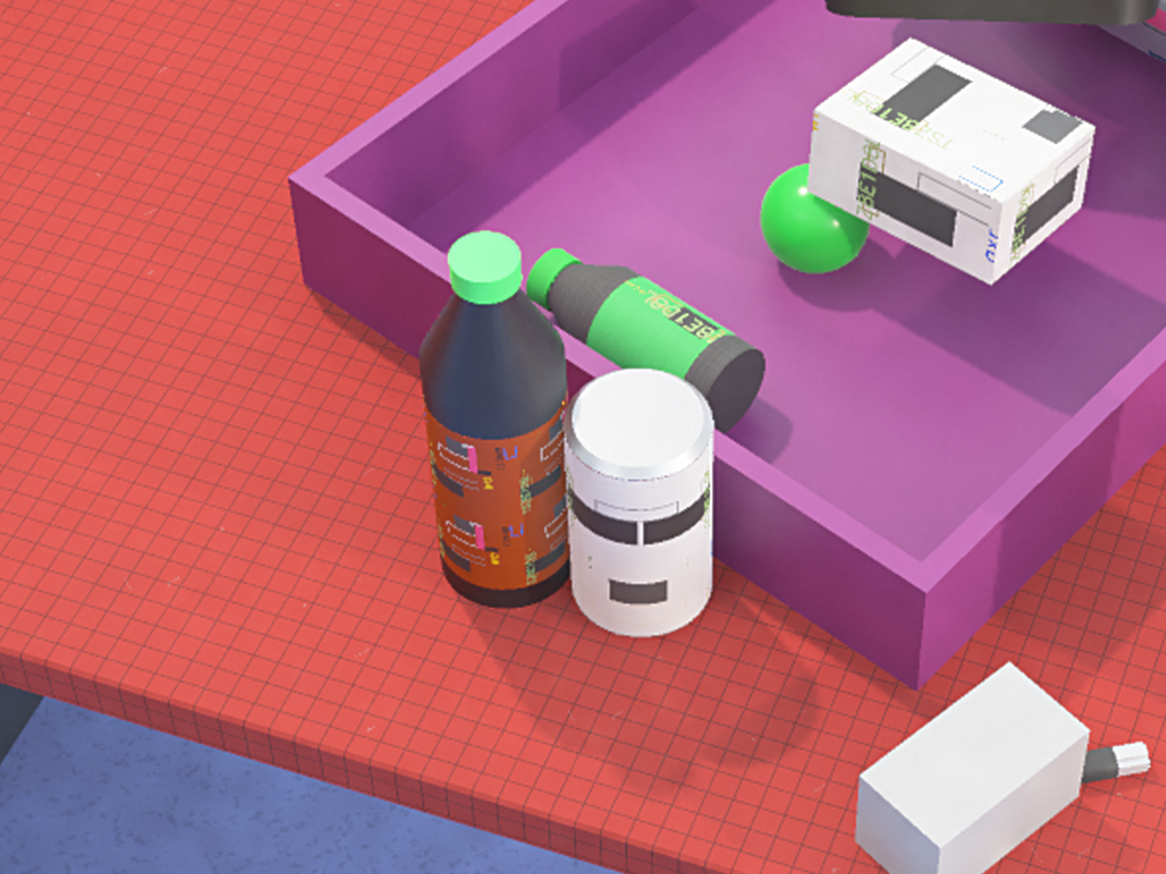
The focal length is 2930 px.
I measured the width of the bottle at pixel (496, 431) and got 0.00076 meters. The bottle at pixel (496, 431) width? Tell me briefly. 0.00076 meters can't be right. It looks like about 0.06 meters.
